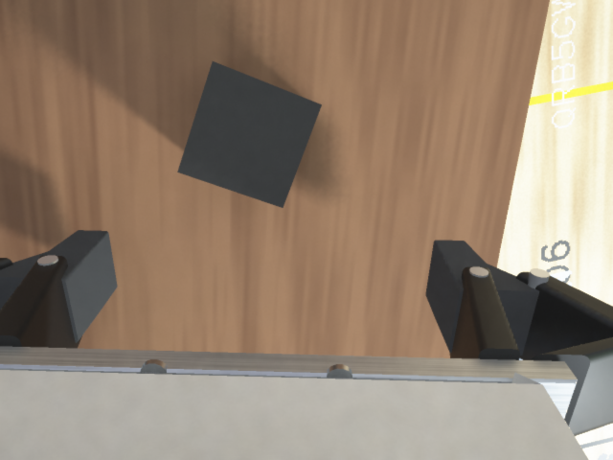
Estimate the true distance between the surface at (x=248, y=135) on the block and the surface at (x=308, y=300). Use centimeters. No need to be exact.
7 cm
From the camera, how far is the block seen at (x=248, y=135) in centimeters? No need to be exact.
12 cm
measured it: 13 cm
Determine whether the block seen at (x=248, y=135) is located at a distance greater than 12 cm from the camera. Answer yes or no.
yes
